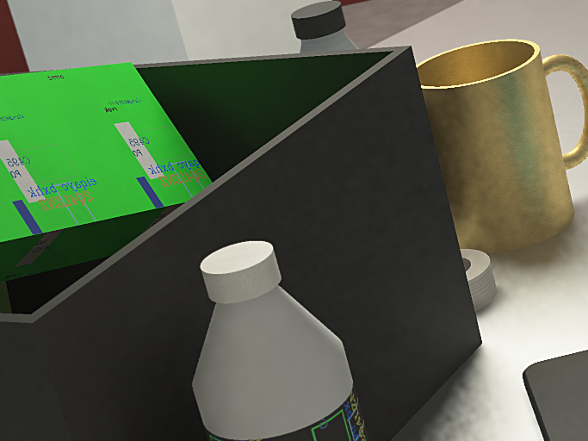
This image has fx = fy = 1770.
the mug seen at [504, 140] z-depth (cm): 103
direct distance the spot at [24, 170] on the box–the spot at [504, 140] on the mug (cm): 30.7
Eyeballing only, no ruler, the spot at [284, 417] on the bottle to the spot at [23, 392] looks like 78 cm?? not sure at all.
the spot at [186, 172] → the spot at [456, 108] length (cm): 17.7
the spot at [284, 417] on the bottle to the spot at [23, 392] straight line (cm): 10.2
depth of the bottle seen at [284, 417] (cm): 69.3
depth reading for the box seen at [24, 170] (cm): 85.9
